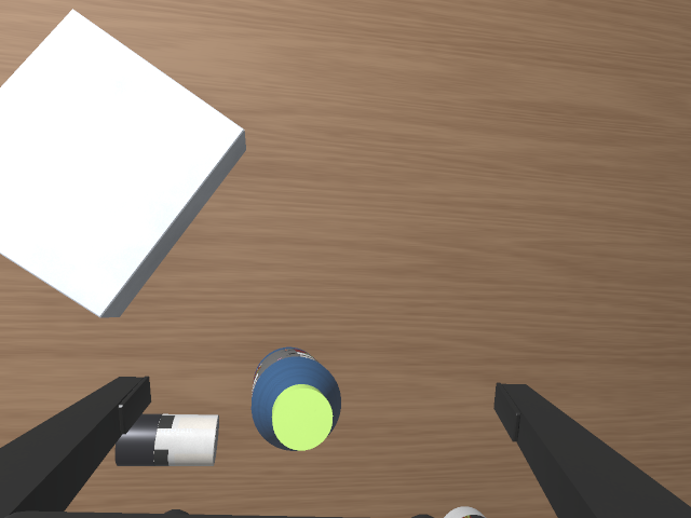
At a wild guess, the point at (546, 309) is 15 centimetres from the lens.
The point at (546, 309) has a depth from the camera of 39.4 centimetres.
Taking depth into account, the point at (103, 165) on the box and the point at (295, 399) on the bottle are 19.9 centimetres apart.
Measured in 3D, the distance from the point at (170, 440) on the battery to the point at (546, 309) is 31 centimetres.
